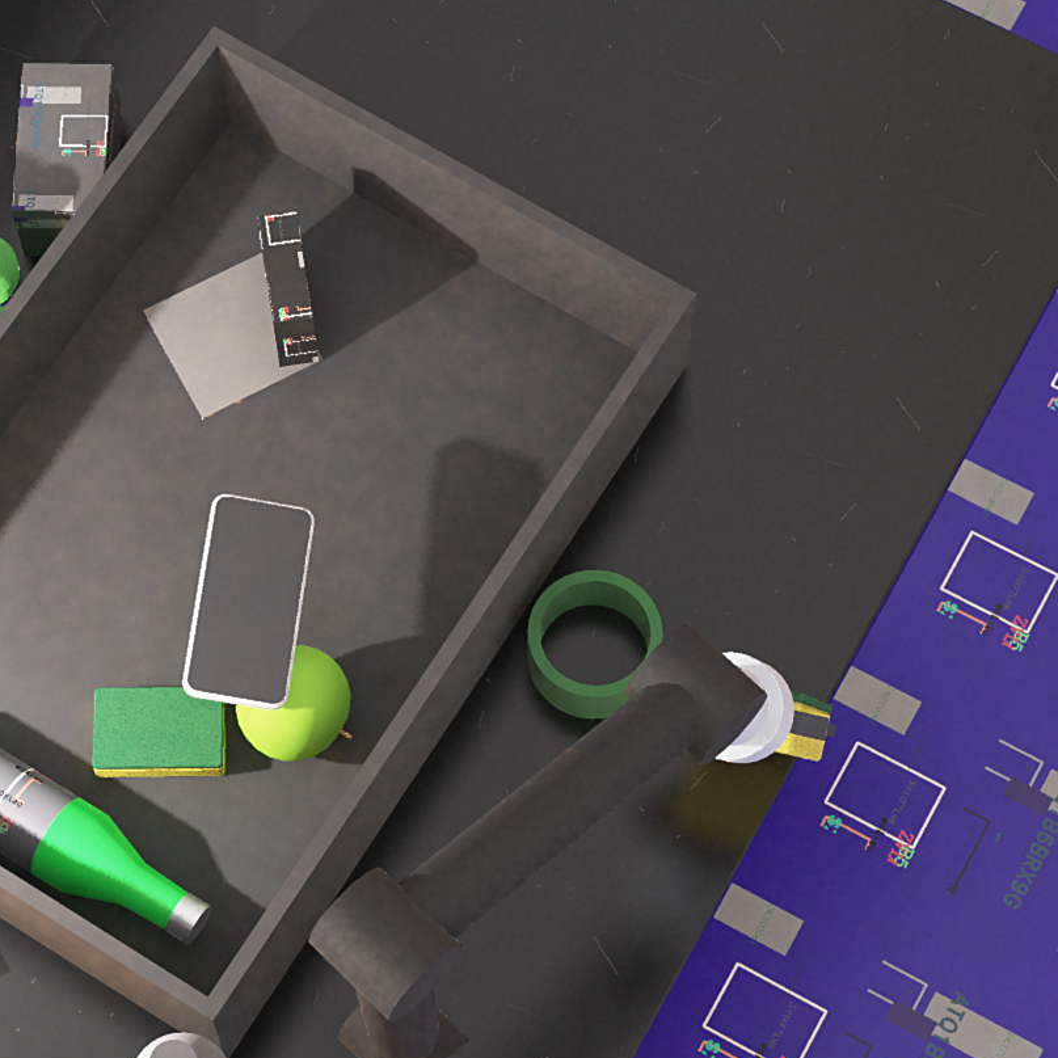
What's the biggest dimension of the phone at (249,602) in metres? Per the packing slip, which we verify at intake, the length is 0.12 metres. 0.12 metres, as you mentioned.
